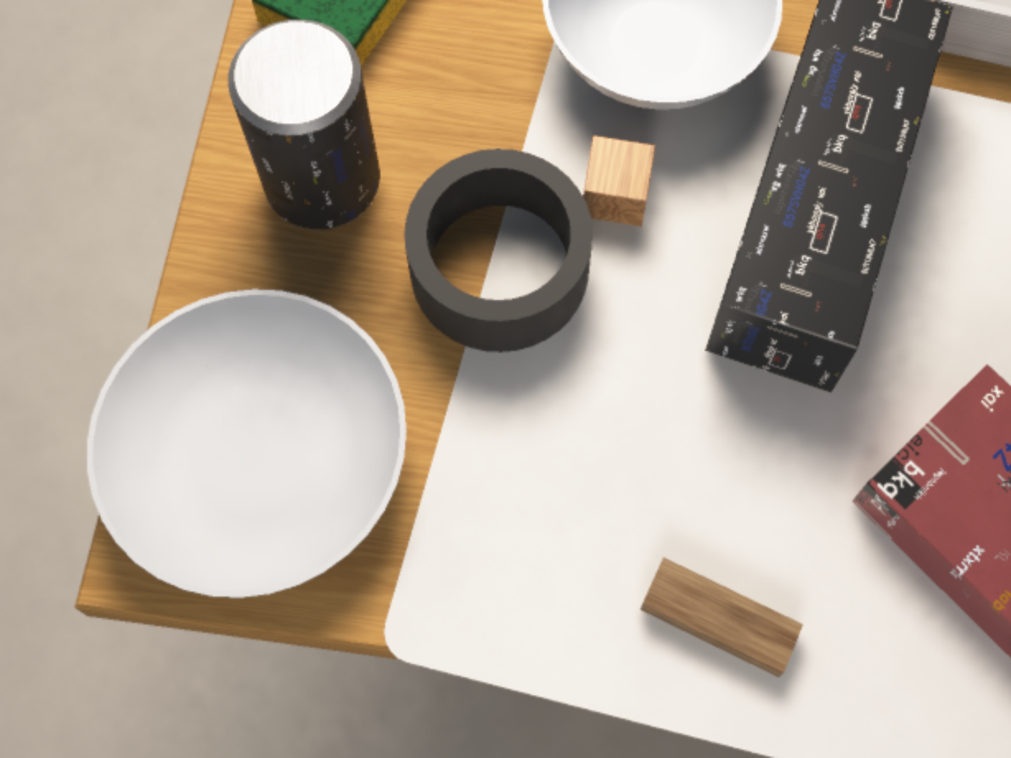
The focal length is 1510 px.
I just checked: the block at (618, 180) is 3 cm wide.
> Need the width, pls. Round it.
3 cm
